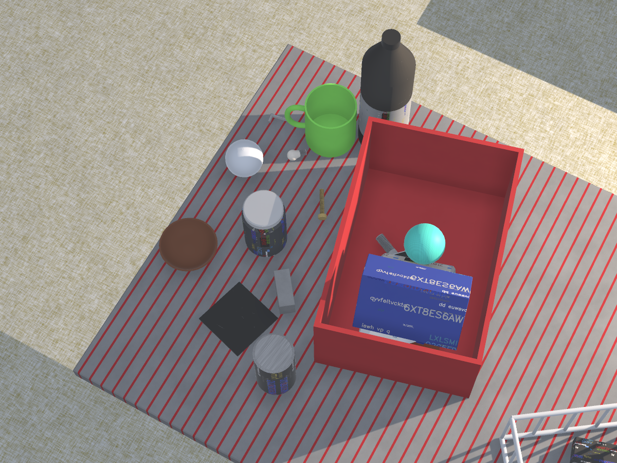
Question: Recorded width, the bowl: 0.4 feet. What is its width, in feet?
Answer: 0.4 feet

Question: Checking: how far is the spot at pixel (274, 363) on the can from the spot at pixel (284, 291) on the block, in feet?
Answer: around 0.7 feet

